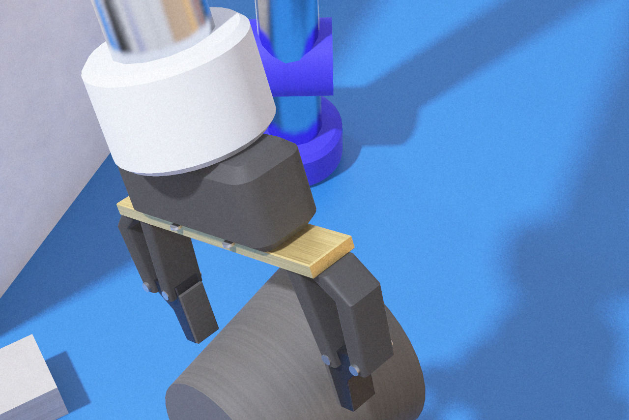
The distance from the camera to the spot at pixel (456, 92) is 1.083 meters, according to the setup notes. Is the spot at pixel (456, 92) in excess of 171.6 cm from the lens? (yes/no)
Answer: No
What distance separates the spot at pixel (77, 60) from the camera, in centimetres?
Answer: 94.5 cm
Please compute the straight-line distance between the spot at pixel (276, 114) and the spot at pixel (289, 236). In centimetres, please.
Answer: 45.4 cm
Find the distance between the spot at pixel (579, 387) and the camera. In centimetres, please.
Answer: 92 cm
